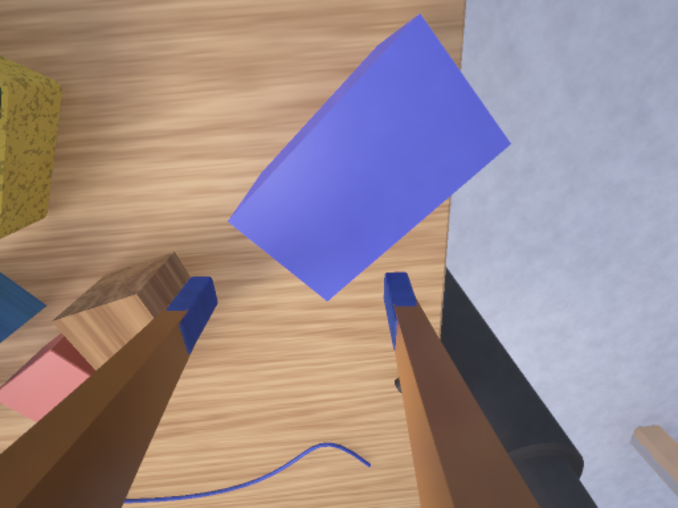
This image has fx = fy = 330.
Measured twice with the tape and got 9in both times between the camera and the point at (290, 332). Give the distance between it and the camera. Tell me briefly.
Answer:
The scene depth at the point at (290, 332) is 9in.
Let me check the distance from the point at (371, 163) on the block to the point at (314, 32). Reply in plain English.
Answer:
Straight-line distance, the point at (371, 163) on the block to the point at (314, 32): 3in.
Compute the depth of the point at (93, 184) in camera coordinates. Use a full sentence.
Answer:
The distance from the camera to the point at (93, 184) is 7in.
